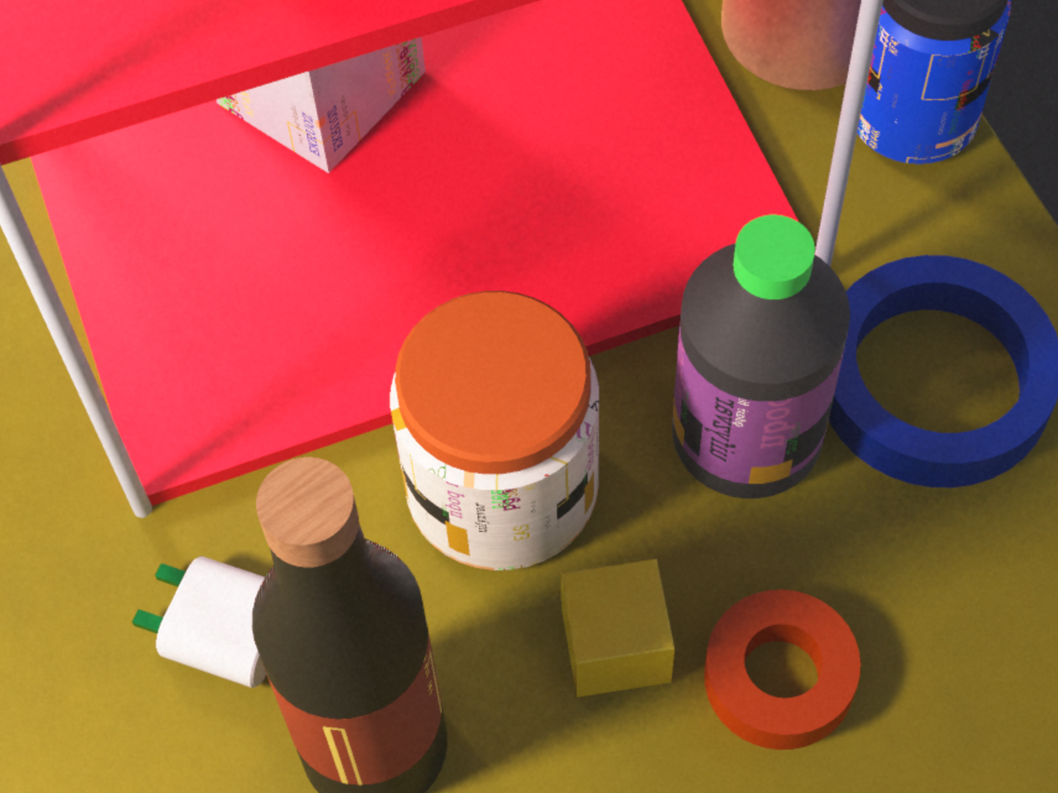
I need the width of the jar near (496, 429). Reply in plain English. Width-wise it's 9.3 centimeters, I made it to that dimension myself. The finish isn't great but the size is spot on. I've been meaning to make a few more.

According to the information above, 9.3 centimeters.

